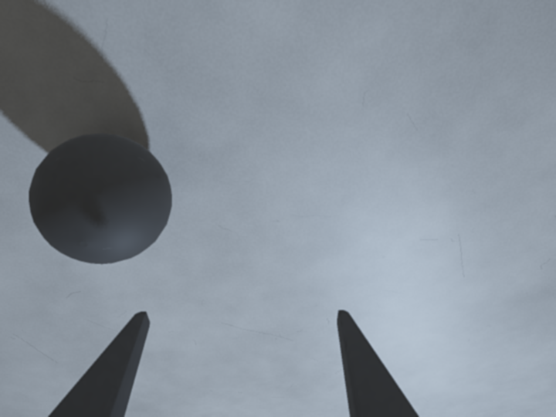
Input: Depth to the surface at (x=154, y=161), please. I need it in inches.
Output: 4.9 inches
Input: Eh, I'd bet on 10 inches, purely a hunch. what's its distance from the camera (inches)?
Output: 4.9 inches
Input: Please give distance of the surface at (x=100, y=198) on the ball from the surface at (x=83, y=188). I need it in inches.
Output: 0.2 inches
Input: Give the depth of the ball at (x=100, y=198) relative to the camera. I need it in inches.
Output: 4.2 inches
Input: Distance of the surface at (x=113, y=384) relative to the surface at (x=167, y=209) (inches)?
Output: 2.2 inches
